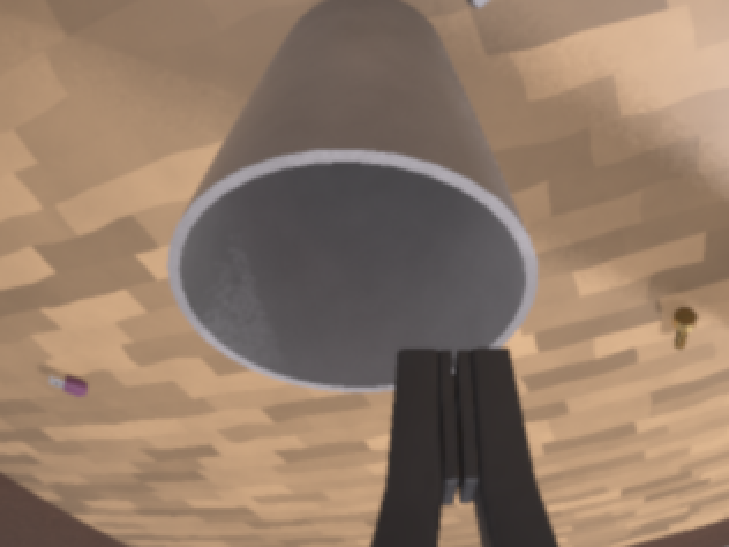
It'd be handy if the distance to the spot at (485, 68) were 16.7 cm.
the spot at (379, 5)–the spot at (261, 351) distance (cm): 11.8
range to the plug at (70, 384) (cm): 40.6
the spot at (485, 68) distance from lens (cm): 22.4
